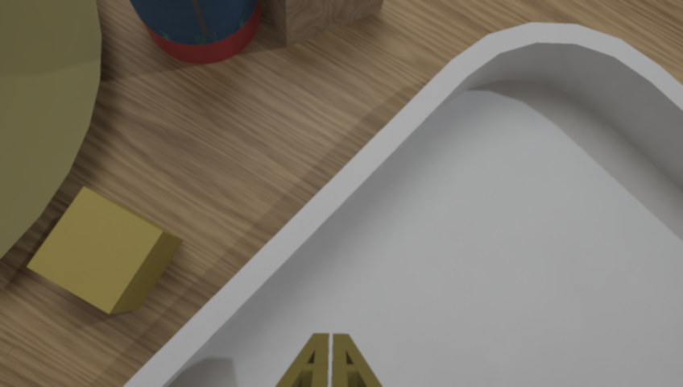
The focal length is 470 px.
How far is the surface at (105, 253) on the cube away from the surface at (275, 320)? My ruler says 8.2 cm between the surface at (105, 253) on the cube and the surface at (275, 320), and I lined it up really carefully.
8.2 cm
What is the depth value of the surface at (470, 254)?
24.2 cm
